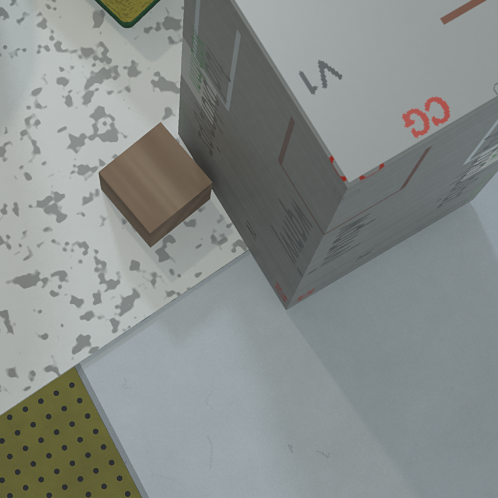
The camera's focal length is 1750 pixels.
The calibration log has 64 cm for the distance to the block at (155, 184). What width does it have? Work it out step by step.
Depth ≈ 64.0 cm (your figure)
Edge pixels: (121, 212), (190, 155)
Apparent size = sqrt((190 - 121)^2 + (212 - 155)^2) = 89 px
Actual size = depth * apparent size / focal length = 64.0 * 89 / 1750 = 3.3 cm
